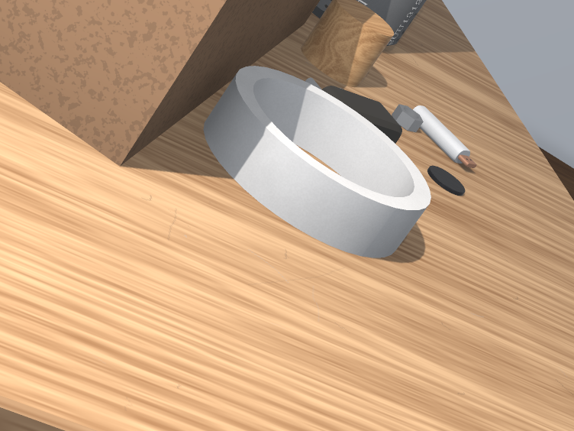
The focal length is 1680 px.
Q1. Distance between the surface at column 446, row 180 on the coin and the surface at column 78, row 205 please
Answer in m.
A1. about 0.276 m

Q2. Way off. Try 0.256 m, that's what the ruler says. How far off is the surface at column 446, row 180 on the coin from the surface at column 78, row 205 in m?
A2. 0.256 m

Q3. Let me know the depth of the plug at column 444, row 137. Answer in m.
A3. about 0.761 m

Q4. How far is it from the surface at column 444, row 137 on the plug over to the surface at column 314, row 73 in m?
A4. about 0.067 m

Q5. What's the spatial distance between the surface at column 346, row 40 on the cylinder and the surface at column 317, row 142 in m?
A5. about 0.107 m

